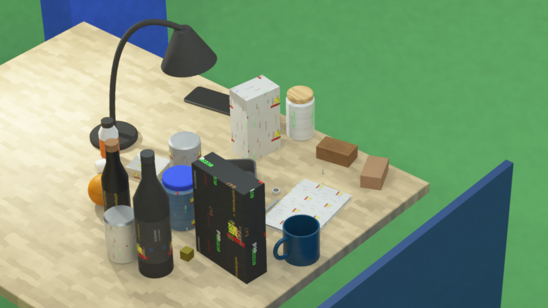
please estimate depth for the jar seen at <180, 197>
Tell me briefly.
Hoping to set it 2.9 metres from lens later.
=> Maybe 3.3 metres.
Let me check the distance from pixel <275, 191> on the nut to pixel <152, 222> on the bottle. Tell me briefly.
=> ~0.4 metres
